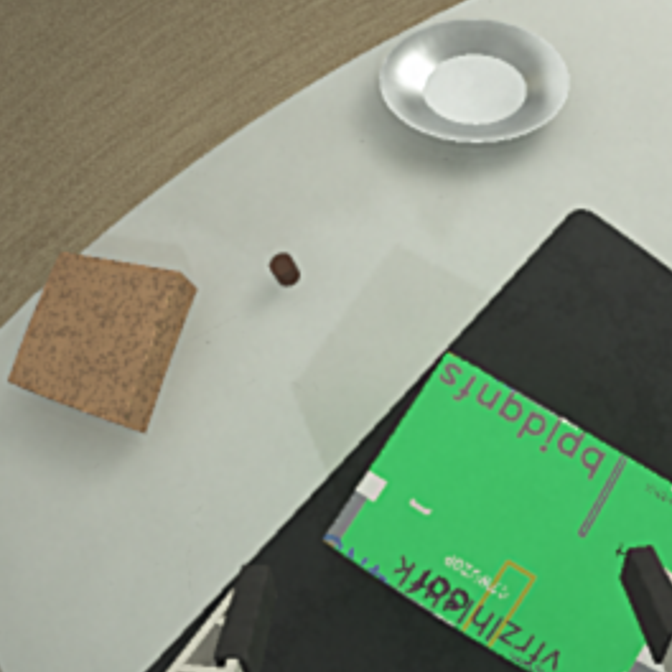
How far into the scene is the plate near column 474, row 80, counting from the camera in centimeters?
42.5 cm
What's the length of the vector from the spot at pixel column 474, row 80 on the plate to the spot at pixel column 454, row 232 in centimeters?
15.2 cm
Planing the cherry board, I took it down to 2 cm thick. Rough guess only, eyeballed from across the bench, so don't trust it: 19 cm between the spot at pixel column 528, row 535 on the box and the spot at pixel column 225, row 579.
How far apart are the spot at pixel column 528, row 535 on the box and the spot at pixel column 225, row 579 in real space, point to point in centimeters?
20 cm
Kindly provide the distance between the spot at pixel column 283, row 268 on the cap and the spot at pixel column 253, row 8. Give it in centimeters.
163.8 cm
